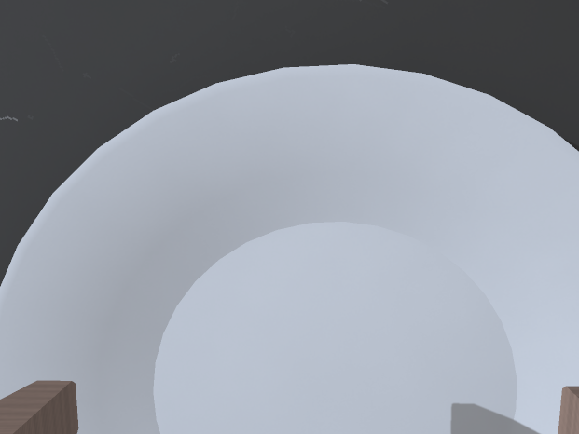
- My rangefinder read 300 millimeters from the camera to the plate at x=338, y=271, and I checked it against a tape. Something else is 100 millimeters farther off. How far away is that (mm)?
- It works out to 400 millimeters.
